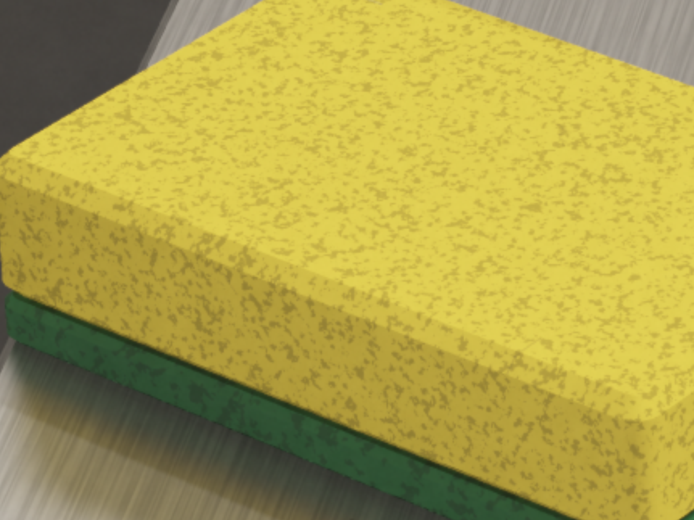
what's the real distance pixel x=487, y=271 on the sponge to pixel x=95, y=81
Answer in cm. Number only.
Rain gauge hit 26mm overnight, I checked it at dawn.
167.2

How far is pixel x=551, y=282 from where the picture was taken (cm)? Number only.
70.6

